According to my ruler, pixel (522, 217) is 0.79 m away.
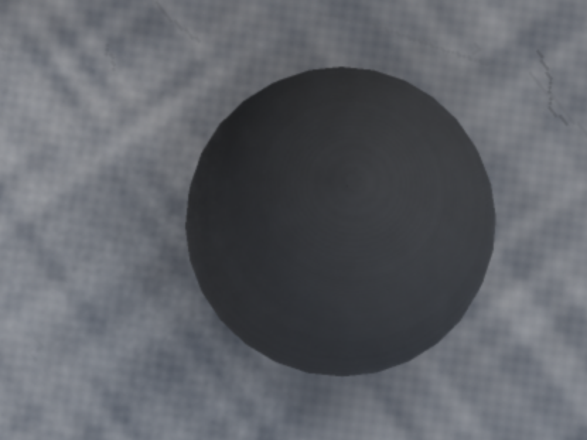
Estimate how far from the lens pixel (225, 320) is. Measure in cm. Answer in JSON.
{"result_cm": 75.4}
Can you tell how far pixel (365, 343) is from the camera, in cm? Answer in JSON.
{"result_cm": 74.3}
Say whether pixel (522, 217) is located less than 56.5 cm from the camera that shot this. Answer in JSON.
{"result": false}
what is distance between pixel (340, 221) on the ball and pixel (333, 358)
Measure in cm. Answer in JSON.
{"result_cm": 2.7}
